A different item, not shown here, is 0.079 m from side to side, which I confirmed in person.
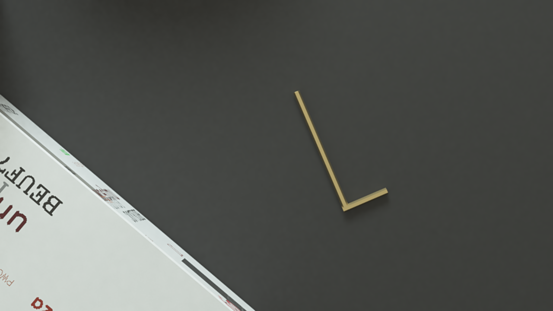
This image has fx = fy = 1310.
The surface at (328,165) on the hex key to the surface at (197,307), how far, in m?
0.117
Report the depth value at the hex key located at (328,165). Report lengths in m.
0.673
